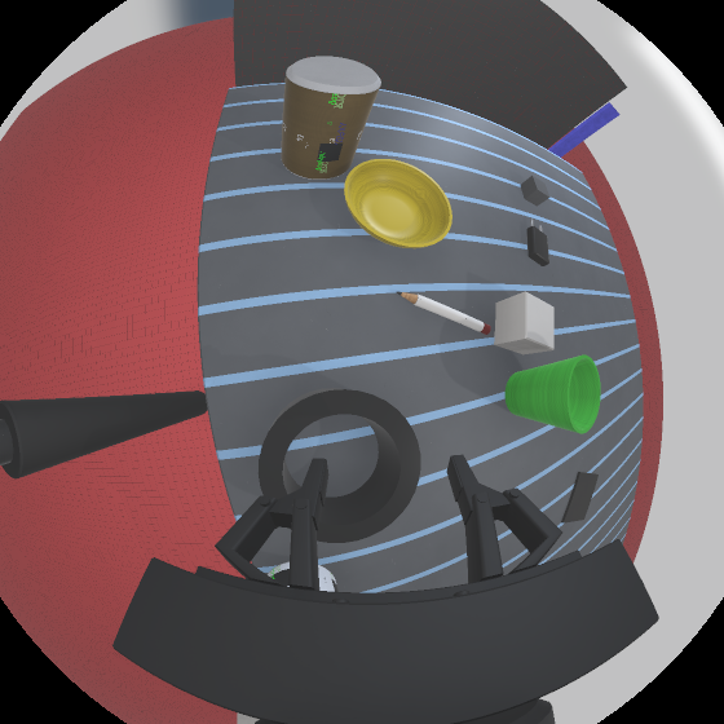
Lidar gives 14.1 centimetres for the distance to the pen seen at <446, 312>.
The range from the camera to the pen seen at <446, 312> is 14.1 centimetres.
